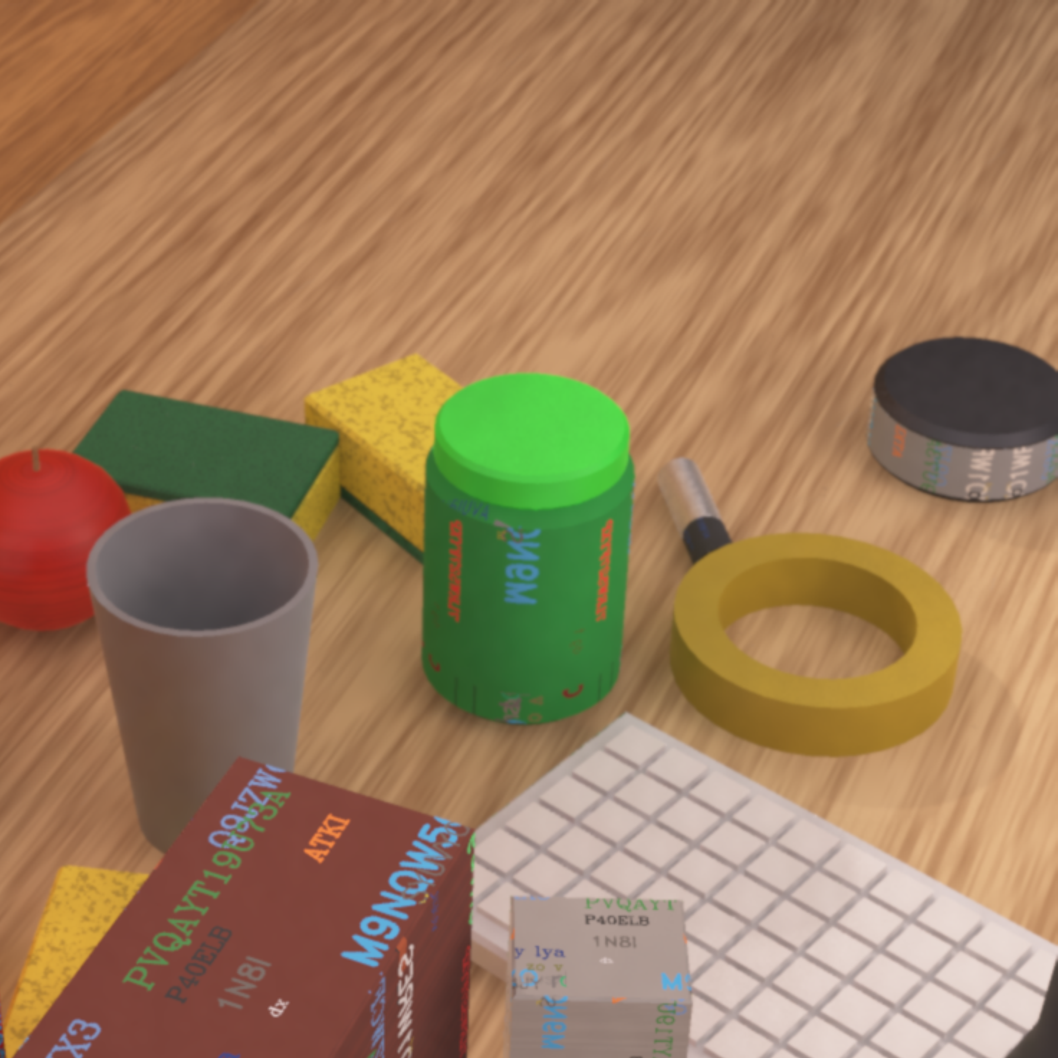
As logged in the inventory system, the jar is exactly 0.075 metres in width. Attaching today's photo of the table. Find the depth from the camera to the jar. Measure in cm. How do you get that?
Real span = 7.5 cm (your figure)
Opposite edges: (425, 541), (628, 556)
Apparent span = √((628 − 425)² + (556 − 541)²) = 204 px
Focal length ≈ 2620 px
Distance from the camera = focal length × real span ÷ apparent span = 2620 × 7.5 ÷ 204 = 96.3 cm
